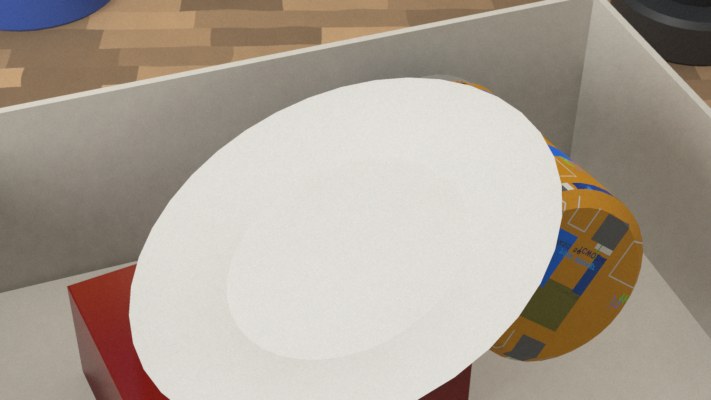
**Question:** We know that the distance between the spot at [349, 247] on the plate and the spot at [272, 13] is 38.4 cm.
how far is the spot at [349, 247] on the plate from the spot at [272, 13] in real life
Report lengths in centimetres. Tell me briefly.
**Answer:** Straight line: 38.4 centimetres.

